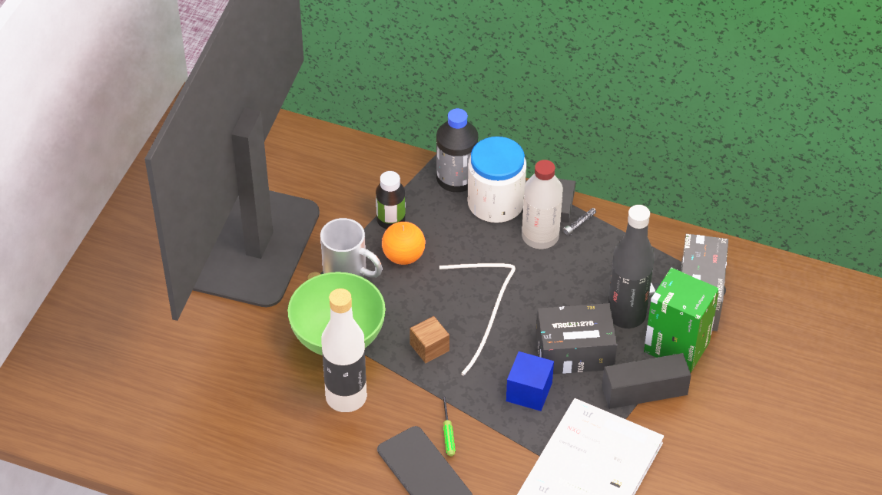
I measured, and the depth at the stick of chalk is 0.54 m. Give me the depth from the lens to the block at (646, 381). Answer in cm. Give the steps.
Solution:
Real span: about 12.9 cm
Edges: (602, 388), (690, 373)
Apparent span = sqrt((690 - 602)^2 + (388 - 373)^2) = 89 px
Focal length: about 1950 px
Distance from the camera = focal length * real span / apparent span = 1950 * 12.9 / 89 = 282.6 cm
